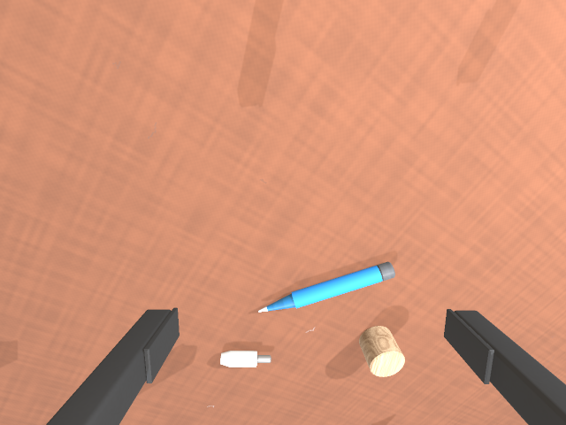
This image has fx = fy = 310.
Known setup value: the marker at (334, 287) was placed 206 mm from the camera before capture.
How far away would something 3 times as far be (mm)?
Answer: 618 mm.
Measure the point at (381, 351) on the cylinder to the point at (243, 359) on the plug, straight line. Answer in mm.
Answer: 100 mm.
